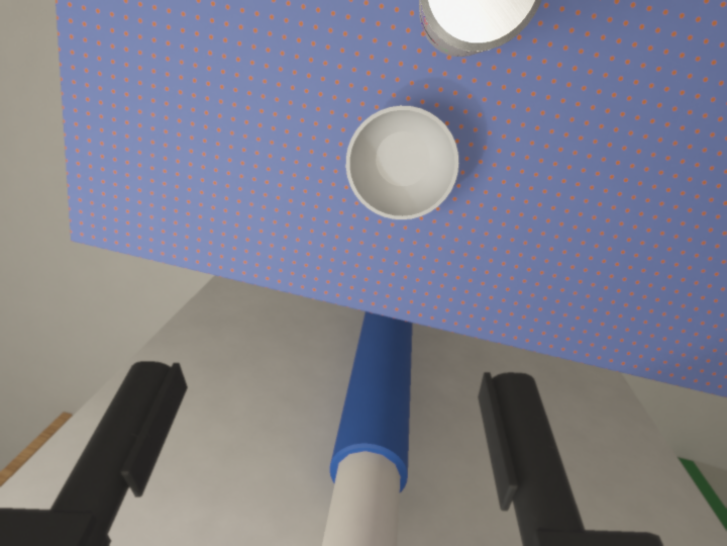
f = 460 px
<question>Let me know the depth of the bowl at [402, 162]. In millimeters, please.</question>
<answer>The camera is separated from the bowl at [402, 162] by 397 millimetres.</answer>
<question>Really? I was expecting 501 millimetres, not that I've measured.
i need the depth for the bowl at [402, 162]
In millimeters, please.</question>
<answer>The z-distance from the camera to the bowl at [402, 162] is 397 millimetres.</answer>
